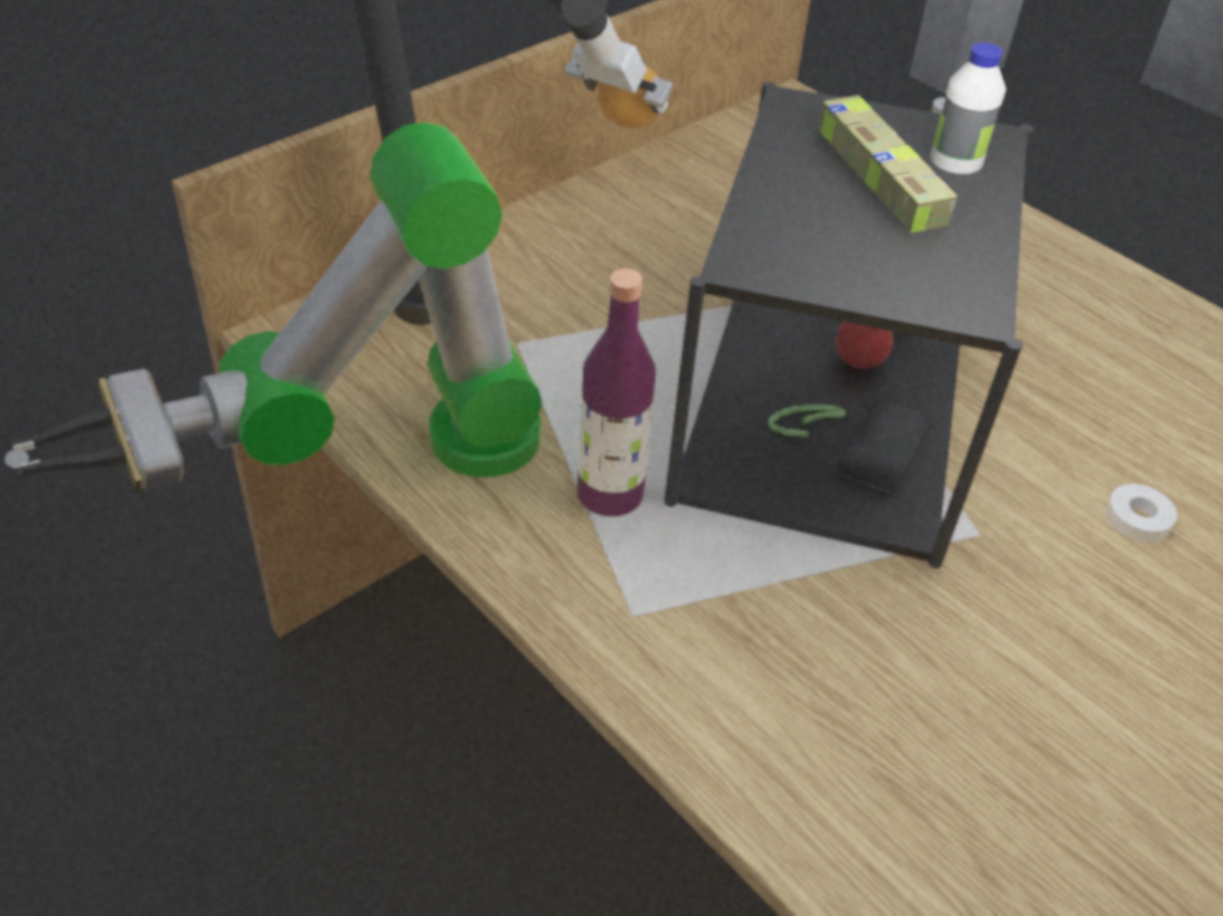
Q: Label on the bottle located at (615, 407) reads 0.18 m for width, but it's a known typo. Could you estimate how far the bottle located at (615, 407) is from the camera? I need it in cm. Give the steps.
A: Real span ≈ 7.3 cm
Opposite edges: (581, 390), (653, 395)
Span in pixels = √((653 - 581)² + (395 - 390)²) = 72 px
Focal length ≈ 1260 px
Depth = focal length × real span / span in pixels = 1260 × 7.3 / 72 = 127.8 cm
